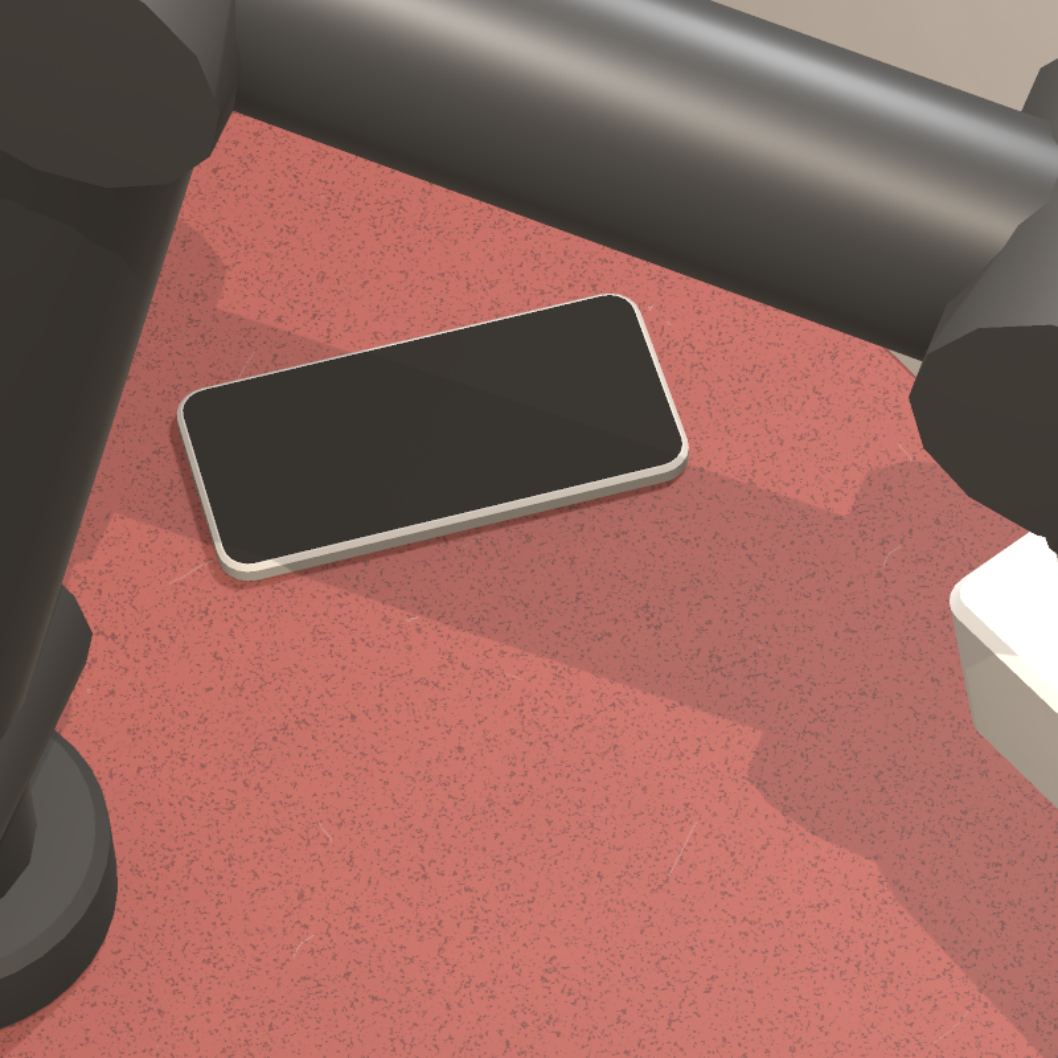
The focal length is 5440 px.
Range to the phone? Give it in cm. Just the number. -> 173
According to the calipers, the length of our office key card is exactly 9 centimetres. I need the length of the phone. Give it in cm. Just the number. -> 15
